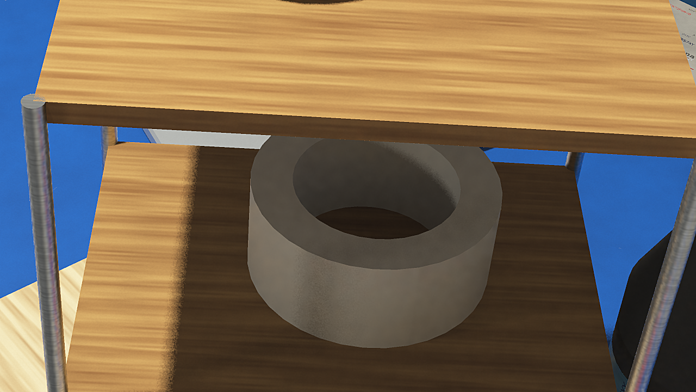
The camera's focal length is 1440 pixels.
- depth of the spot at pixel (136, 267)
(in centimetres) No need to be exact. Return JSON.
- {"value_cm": 66}
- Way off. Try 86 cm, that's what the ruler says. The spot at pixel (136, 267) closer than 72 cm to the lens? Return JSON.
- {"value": false}
